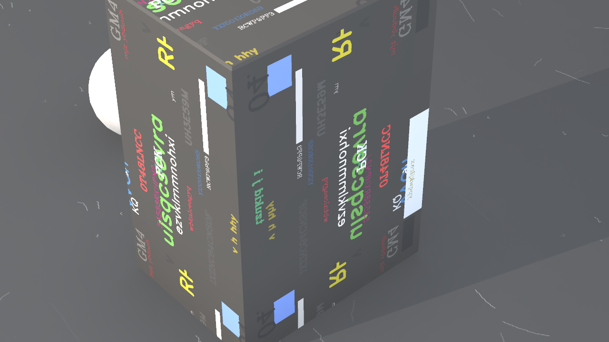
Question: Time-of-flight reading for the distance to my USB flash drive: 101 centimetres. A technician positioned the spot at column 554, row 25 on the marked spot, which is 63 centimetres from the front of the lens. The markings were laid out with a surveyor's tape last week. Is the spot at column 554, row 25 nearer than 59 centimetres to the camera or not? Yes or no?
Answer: No.

